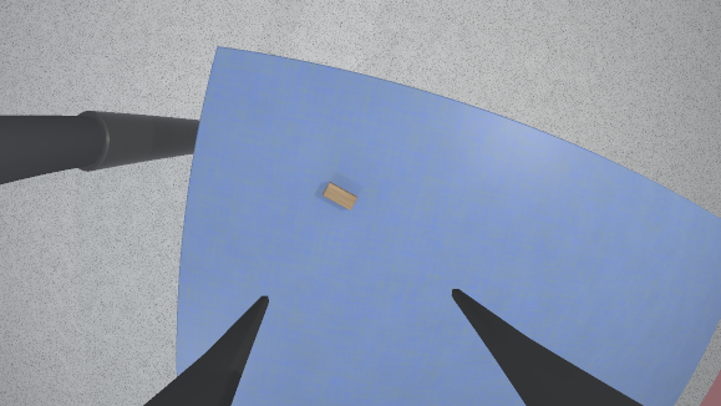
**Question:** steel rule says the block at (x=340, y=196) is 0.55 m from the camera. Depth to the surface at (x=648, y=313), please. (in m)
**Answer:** 0.692 m.

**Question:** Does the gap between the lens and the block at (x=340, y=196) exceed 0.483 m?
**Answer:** Yes.

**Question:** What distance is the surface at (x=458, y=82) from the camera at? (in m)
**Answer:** 1.613 m.

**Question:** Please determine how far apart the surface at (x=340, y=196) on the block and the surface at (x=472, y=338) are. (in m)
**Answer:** 0.394 m.

